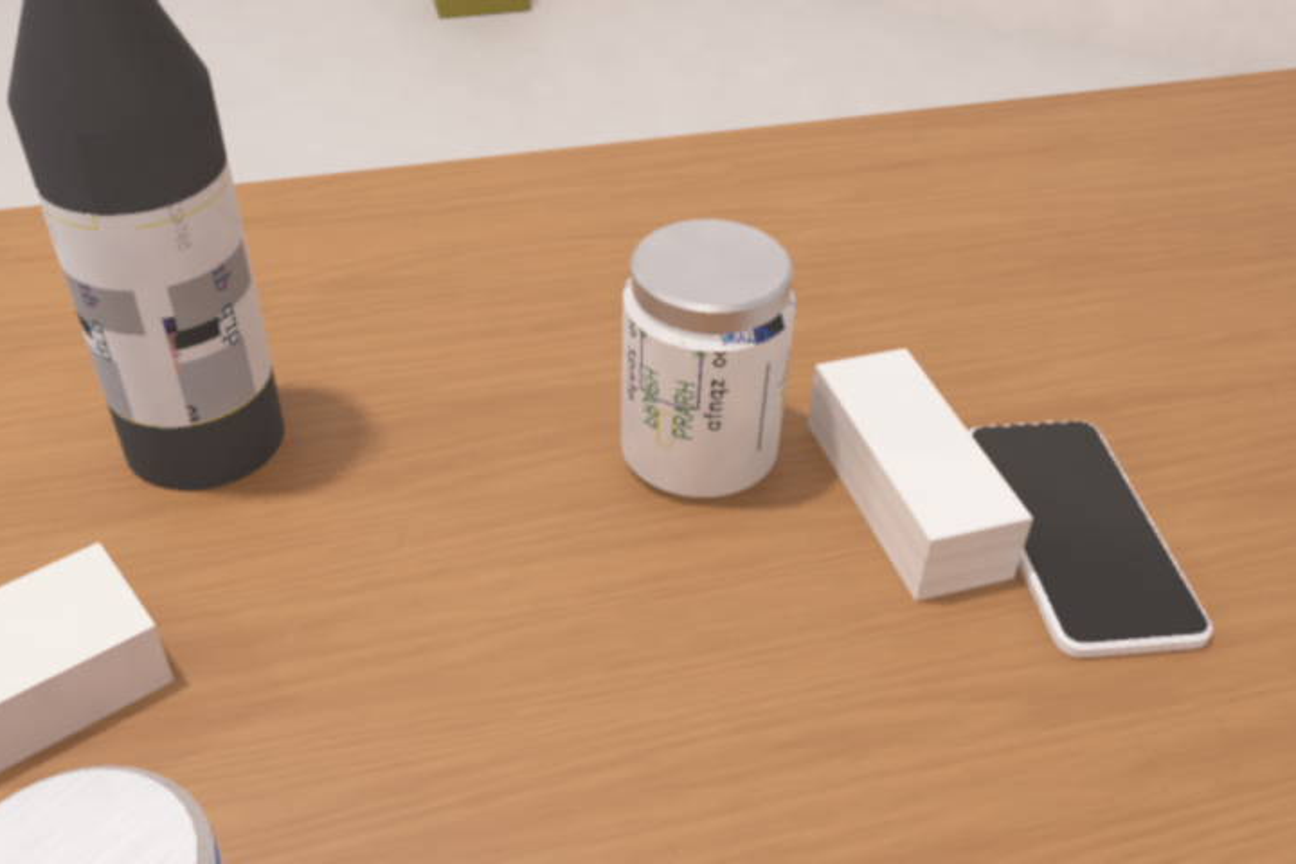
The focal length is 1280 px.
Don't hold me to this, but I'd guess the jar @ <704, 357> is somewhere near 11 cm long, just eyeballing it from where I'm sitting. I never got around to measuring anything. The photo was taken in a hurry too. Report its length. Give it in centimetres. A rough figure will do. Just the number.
13
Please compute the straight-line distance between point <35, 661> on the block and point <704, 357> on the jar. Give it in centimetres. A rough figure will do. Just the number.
29
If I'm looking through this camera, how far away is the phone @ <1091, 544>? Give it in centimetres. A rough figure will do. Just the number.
58
